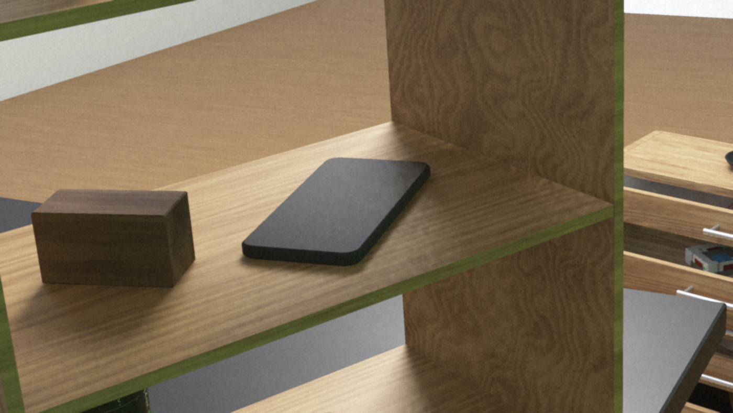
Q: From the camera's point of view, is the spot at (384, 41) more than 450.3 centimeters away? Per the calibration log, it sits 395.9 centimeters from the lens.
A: No
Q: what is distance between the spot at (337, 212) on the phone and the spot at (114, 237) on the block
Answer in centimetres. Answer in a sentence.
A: Going straight from the spot at (337, 212) on the phone to the spot at (114, 237) on the block covers 10.9 centimeters.
